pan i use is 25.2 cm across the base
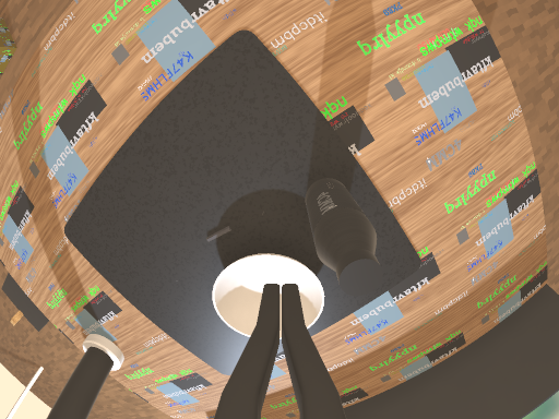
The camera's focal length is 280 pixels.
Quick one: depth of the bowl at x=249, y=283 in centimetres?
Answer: About 35.8 cm.
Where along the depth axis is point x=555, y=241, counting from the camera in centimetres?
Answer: About 121.6 cm.
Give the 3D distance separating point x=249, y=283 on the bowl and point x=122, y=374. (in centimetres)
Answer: About 42 cm.
